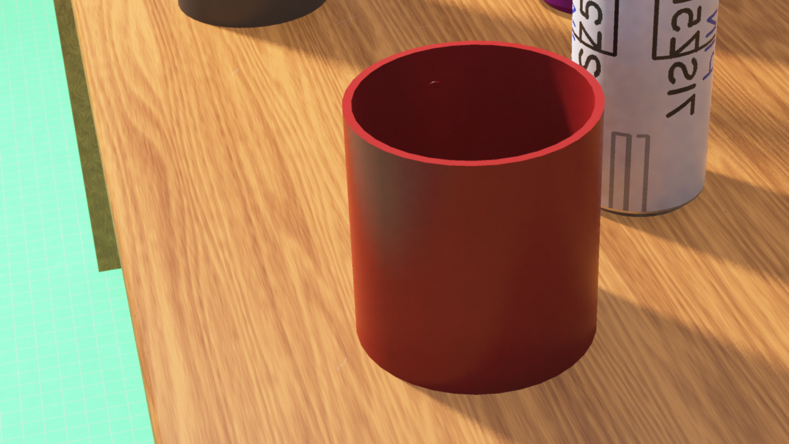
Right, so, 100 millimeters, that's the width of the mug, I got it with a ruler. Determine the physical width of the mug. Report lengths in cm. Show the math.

Real size = 10.0 cm (as stated)
No estimate is needed, so the answer is 10.0 cm.
